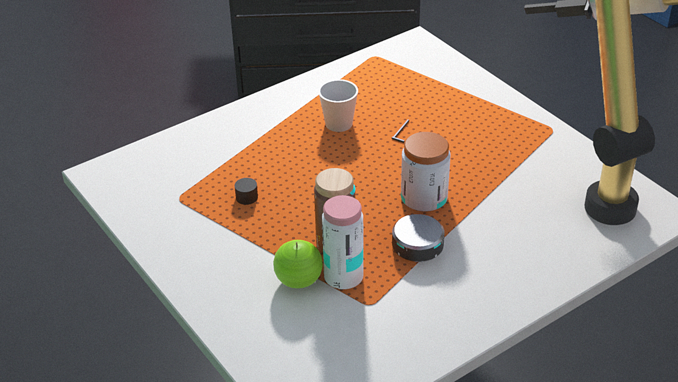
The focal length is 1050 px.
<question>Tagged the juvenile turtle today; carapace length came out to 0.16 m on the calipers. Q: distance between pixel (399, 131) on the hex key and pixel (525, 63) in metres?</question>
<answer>A straight line from pixel (399, 131) on the hex key to pixel (525, 63) would be 1.38 m long.</answer>
